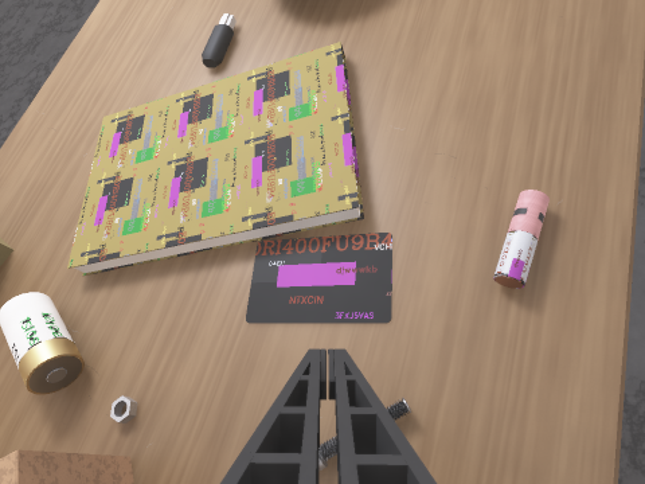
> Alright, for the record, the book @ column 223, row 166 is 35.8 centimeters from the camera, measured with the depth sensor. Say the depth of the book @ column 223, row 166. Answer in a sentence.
You said it's 35.8 centimeters.
